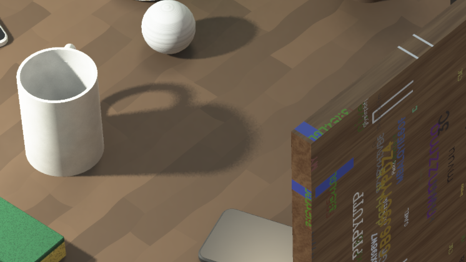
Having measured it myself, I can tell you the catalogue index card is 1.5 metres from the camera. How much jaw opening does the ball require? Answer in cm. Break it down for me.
Distance from the camera ≈ 263.0 cm
Endpoints: (142, 27), (195, 27)
Apparent size = 195 - 142 = 53 px
Focal length ≈ 2520 px
Actual size = distance from the camera · apparent size / focal length = 263.0 · 53 / 2520 = 5.5 cm
